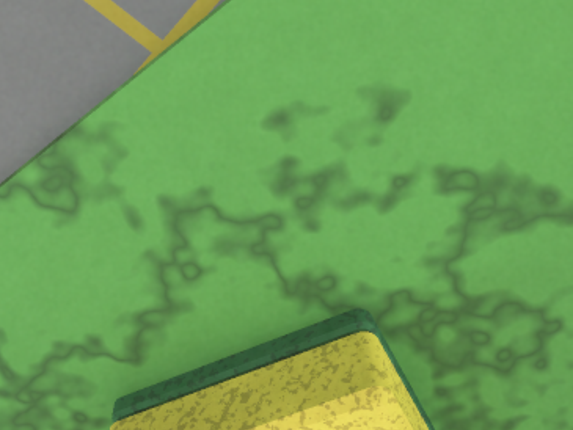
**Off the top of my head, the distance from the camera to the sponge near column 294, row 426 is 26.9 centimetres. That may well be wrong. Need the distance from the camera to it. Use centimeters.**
14.3 centimetres

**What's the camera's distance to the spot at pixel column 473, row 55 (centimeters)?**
12.8 centimetres

